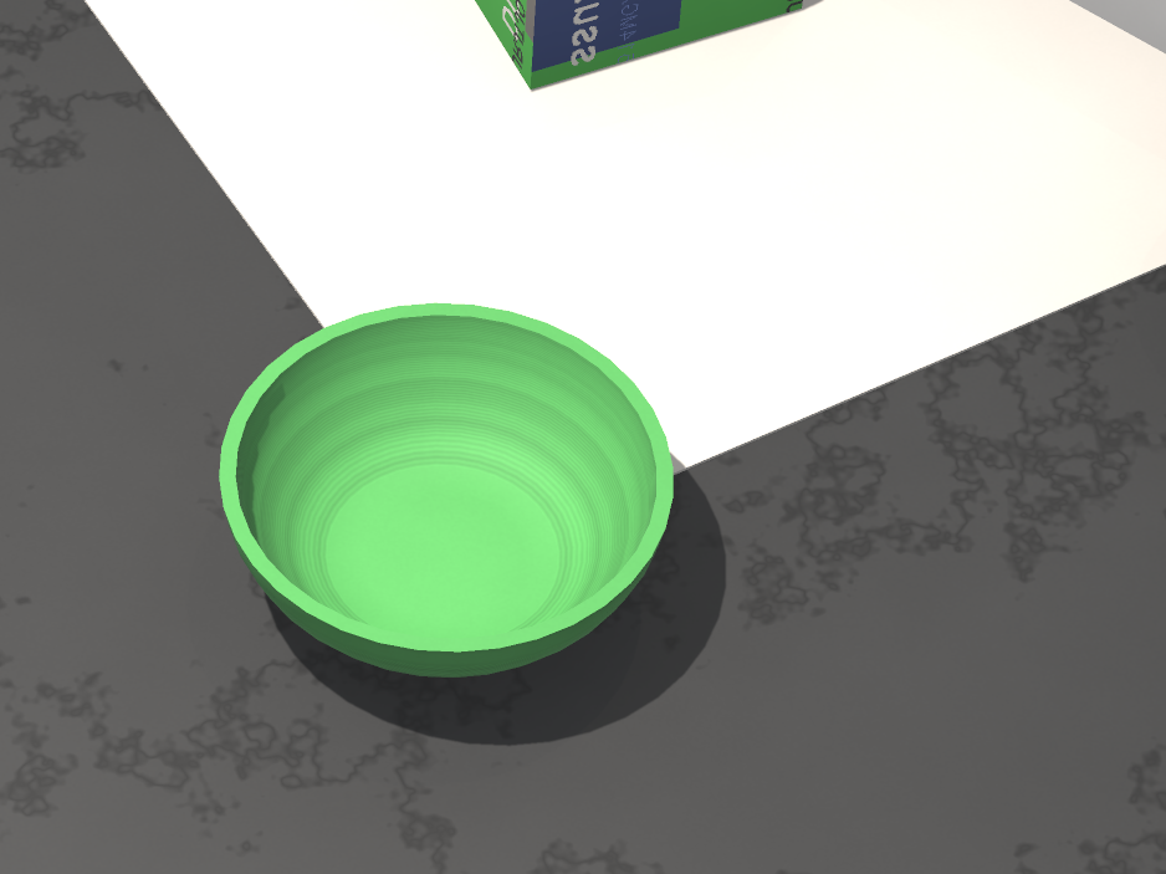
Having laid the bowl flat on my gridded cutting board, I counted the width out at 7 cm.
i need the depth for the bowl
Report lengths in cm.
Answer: 84
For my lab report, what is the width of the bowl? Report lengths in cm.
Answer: 7
